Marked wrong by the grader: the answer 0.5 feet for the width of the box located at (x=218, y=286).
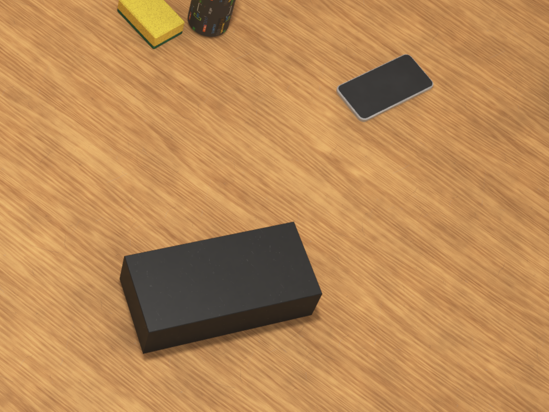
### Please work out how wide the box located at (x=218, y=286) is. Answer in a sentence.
It measures about 0.4 feet.

